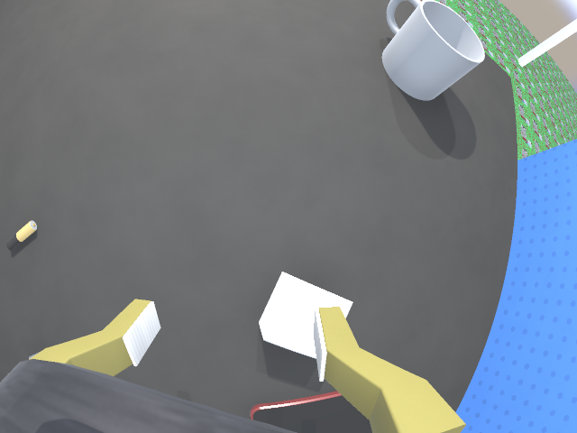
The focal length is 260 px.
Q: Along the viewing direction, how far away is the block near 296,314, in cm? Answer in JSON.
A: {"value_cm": 16}
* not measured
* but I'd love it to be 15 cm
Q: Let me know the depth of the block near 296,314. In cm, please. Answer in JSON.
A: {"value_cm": 16}
